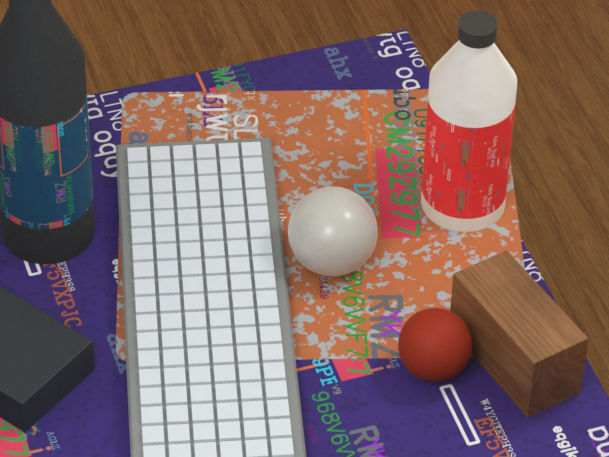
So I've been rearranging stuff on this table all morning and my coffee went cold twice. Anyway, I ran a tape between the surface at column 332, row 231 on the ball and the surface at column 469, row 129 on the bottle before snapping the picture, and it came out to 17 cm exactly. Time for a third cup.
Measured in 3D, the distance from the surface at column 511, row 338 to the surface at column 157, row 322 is 36 cm.
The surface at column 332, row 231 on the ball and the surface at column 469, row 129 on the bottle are 17 cm apart.
